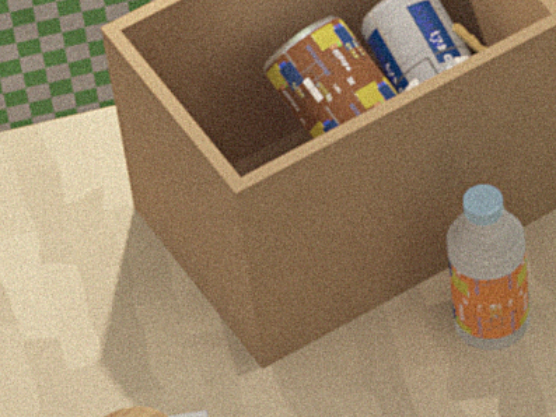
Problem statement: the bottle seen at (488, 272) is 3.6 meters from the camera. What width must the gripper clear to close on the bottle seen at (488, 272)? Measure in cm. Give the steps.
Depth ≈ 360.0 cm (from the question)
Opposite edges: (450, 270), (526, 264)
Span in the image = √((526 - 450)² + (270 - 264)²) = 76 px
Focal length ≈ 4090 px
Physical span = depth · span in the image / focal length = 360.0 · 76 / 4090 = 6.7 cm
